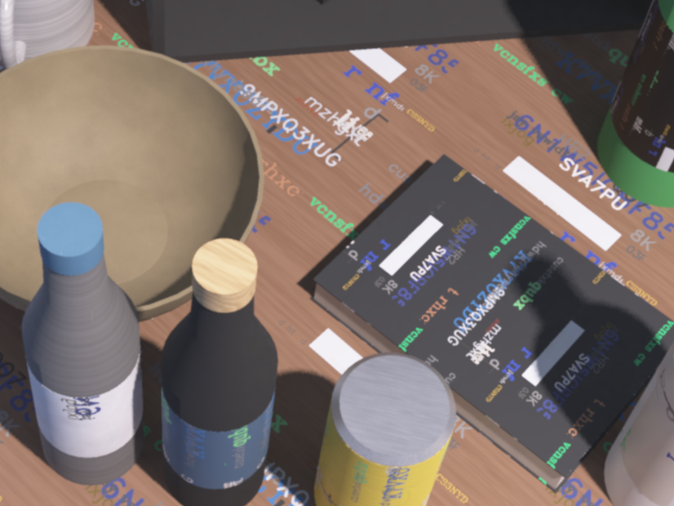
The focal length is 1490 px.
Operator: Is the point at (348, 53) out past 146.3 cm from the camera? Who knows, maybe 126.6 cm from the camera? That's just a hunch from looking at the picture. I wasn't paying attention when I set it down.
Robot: No
